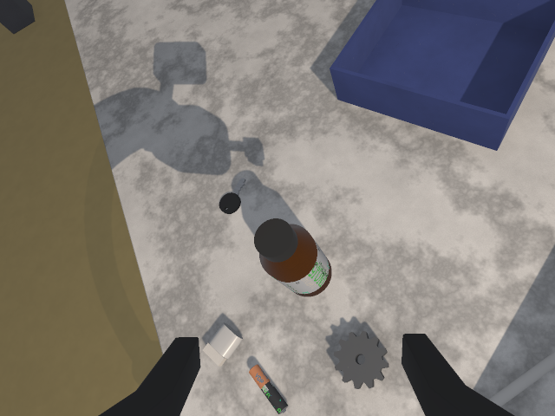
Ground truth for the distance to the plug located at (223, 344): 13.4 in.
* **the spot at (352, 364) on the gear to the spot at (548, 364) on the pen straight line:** 5.7 in
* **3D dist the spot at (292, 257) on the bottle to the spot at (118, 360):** 46.9 in
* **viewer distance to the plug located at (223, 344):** 13.4 in
